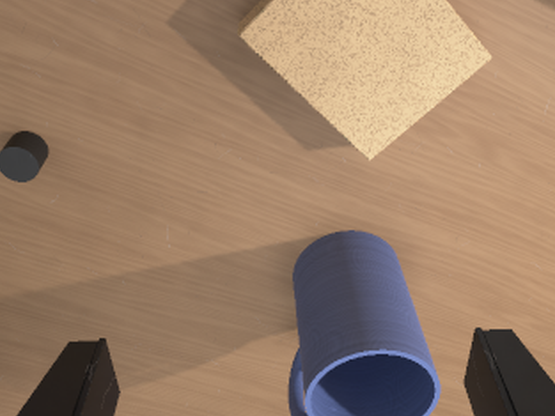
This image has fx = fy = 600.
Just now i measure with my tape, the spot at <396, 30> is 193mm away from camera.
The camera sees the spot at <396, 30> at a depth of 193mm.
